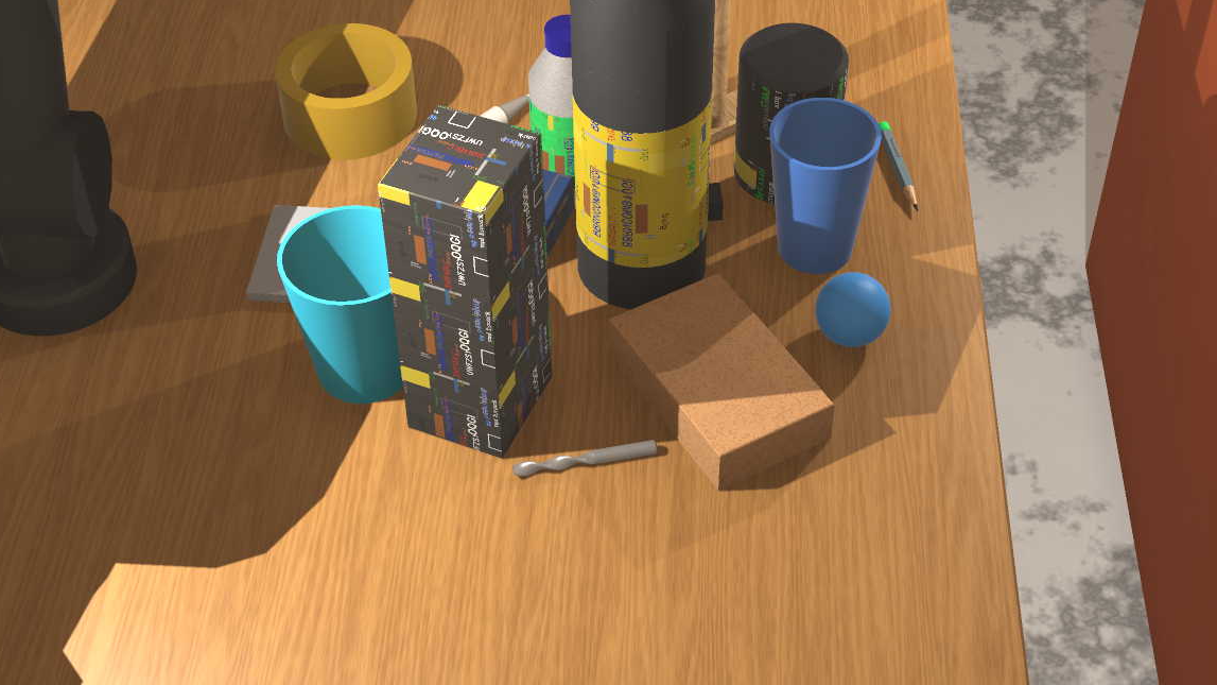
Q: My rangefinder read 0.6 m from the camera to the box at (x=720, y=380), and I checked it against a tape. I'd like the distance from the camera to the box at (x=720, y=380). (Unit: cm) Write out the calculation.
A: Distance from the camera = 60.0 cm (as stated)
So the depth is 60.0 cm.
